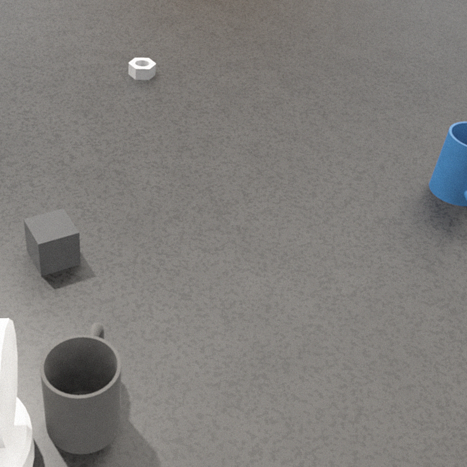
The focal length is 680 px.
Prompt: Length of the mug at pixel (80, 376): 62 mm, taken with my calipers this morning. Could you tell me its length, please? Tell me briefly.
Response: 62 mm end to end.

